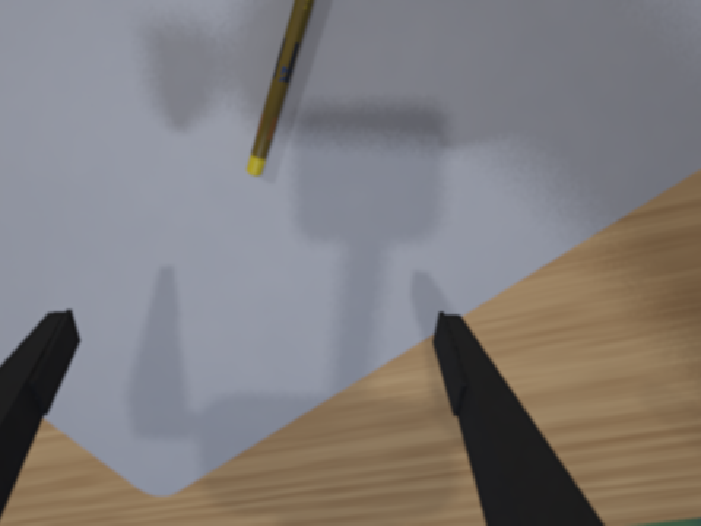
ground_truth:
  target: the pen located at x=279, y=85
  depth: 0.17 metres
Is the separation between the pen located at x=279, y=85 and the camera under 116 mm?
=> no
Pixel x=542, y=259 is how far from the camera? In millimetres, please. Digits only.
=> 203
